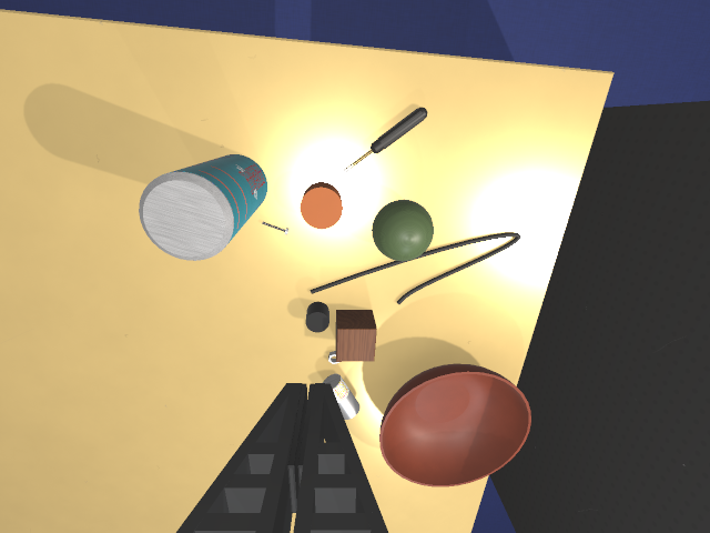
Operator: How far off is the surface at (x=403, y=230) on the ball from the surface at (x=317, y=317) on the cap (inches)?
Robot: 5.1 inches
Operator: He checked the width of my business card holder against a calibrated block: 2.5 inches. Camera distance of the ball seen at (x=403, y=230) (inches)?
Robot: 11.5 inches
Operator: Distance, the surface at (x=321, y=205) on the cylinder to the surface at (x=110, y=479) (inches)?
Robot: 18.2 inches
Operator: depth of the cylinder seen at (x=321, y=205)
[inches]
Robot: 12 inches
